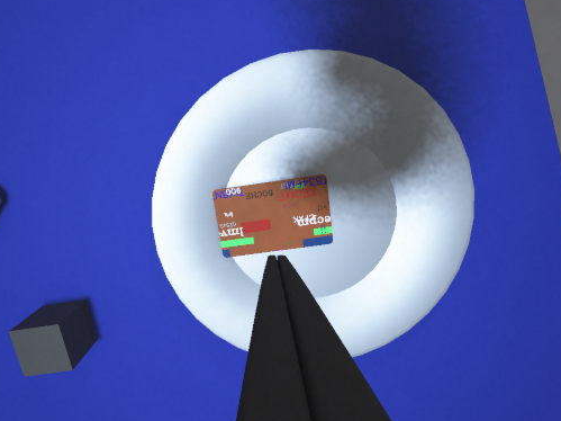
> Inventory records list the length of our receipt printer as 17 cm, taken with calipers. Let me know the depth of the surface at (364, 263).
26.6 cm
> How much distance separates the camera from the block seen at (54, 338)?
22.7 cm
